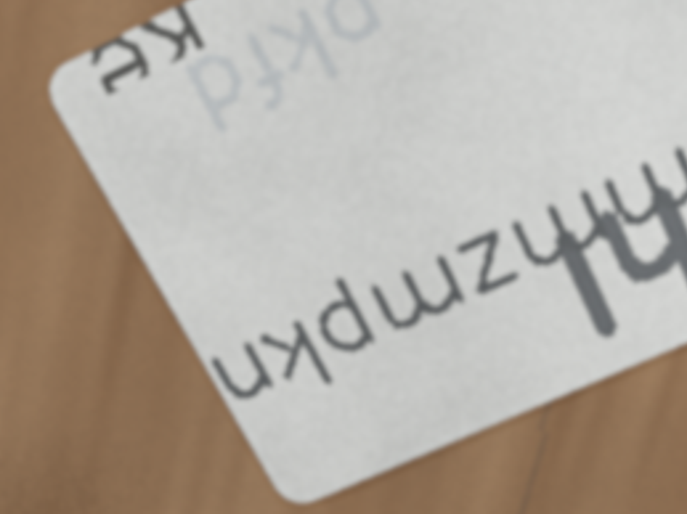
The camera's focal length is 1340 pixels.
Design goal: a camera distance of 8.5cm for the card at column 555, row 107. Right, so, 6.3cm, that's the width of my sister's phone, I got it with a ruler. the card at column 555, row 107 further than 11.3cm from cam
yep
